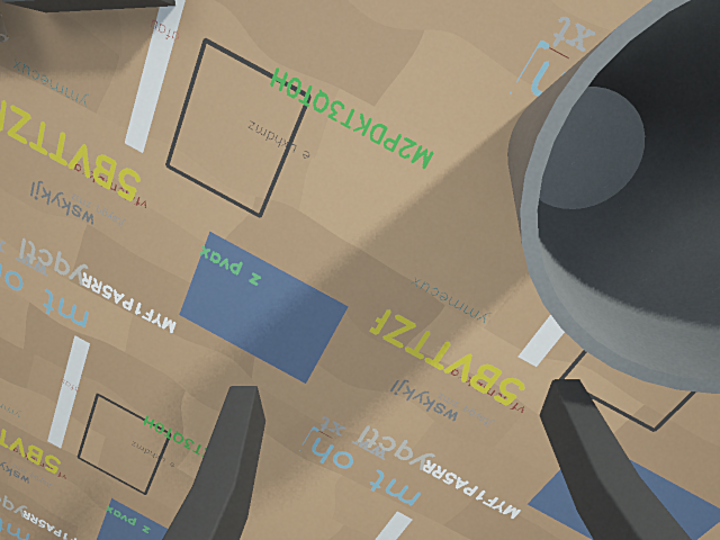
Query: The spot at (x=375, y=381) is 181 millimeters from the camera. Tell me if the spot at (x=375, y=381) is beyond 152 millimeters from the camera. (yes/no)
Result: yes
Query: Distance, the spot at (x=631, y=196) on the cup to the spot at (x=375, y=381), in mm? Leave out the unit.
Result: 113
